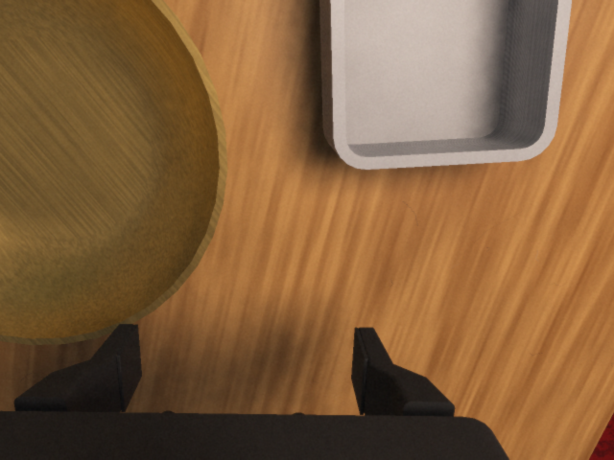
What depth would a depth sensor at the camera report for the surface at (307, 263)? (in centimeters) 22.8 centimeters
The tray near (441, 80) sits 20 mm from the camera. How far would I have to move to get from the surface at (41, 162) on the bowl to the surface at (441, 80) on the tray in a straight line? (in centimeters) 17.5 centimeters
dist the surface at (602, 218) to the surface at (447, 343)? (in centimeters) 9.3 centimeters
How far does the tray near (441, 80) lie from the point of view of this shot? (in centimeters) I think there's been a mix-up: it looks like 20.4 centimeters, not 20 mm.
